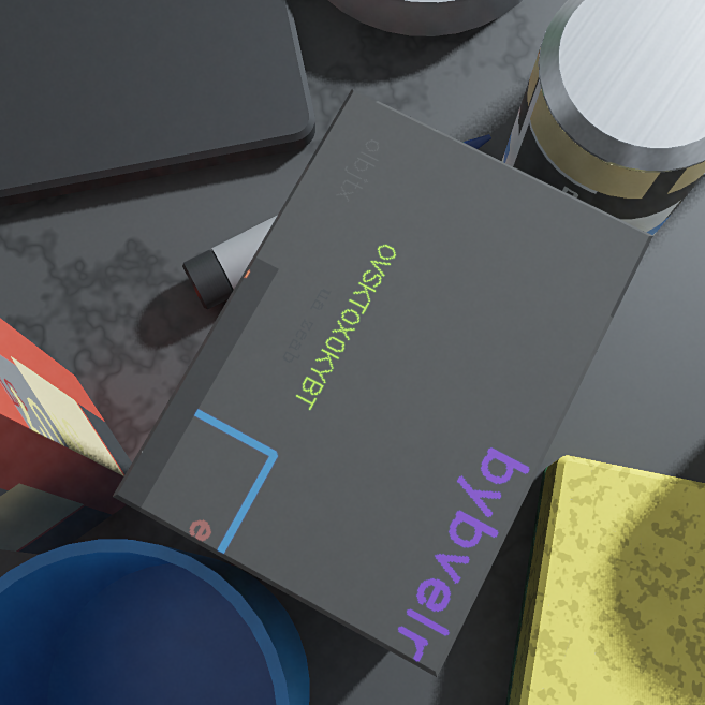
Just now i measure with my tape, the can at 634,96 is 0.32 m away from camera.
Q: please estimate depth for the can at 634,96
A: 0.32 m
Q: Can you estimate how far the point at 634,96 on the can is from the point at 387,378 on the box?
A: 0.127 m
